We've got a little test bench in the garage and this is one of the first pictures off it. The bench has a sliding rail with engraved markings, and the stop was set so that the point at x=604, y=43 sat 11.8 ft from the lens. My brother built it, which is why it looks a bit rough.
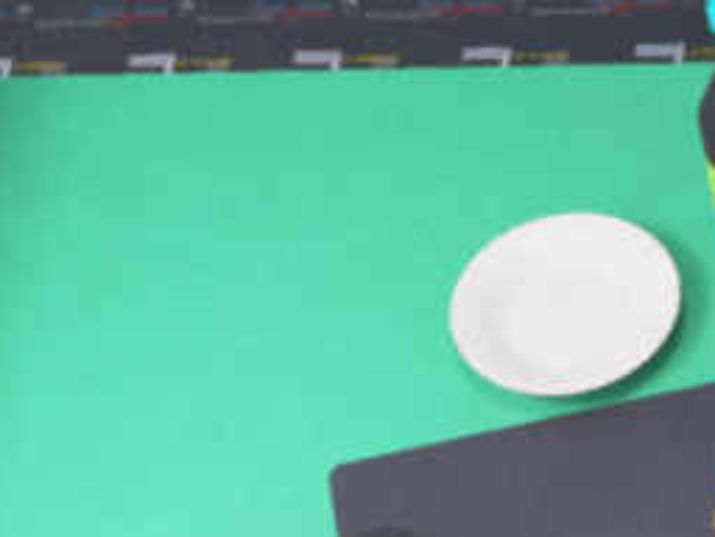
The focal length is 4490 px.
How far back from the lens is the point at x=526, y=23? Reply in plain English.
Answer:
That's 11.9 ft.
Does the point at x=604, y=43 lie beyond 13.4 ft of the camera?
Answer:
No
